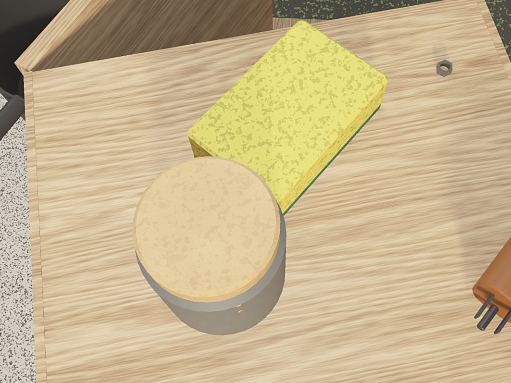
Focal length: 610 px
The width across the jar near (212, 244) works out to 7.1 cm.
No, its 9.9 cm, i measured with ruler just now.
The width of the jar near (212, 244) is 9.9 cm.
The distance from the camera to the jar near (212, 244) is 38.3 cm.
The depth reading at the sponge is 51.5 cm.
